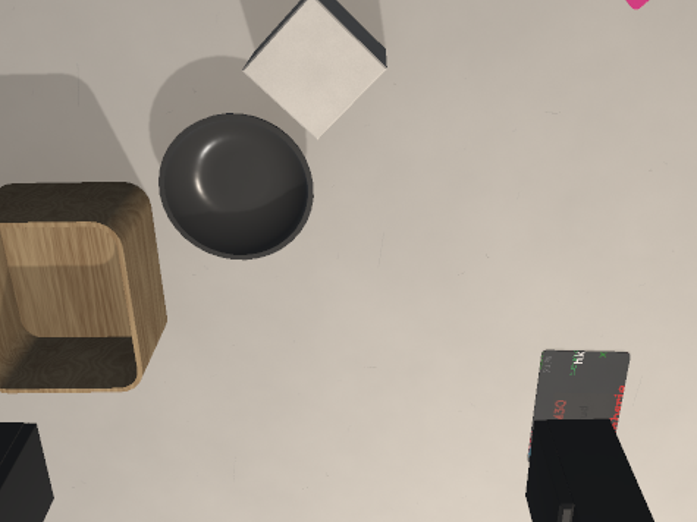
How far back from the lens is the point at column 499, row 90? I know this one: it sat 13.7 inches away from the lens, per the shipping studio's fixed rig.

It's 13.7 inches.

